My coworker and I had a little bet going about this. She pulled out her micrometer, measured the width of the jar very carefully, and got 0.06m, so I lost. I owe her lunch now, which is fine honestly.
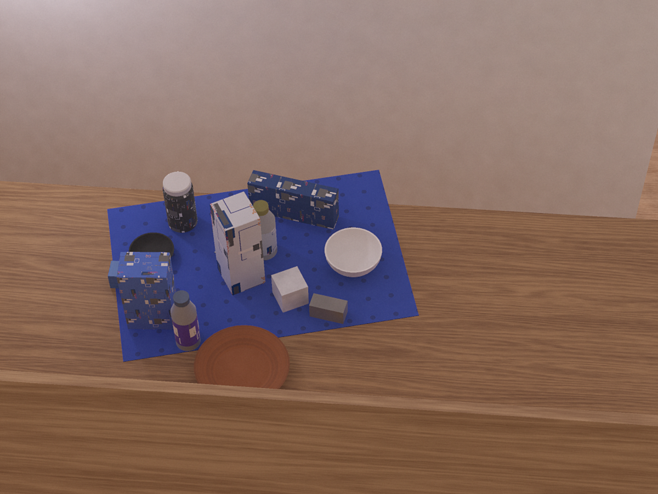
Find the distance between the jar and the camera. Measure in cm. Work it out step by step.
Actual size = 6.0 cm, as given
Endpoints: (165, 204), (194, 200)
Size in the image = sqrt((194 - 165)^2 + (204 - 200)^2) = 29 px
Focal length ≈ 1380 px
Distance from the camera = focal length * actual size / size in the image = 1380 * 6.0 / 29 = 285.5 cm
